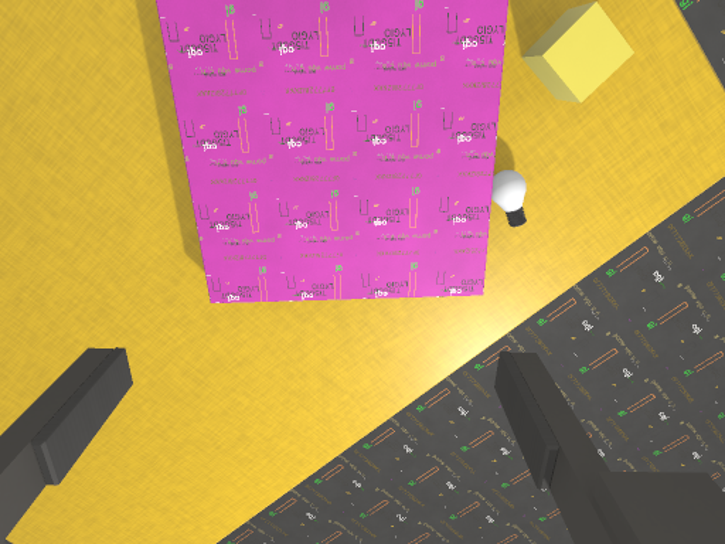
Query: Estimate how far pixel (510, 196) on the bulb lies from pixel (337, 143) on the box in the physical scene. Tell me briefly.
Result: About 11.4 cm apart.
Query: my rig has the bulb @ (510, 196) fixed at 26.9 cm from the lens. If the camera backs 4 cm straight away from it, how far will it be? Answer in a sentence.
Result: That would be 30.9 cm.
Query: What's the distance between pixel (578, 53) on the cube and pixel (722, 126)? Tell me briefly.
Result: Straight line: 11.9 cm.
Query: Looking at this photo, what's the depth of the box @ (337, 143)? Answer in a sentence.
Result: The camera is 25.3 cm from the box @ (337, 143).
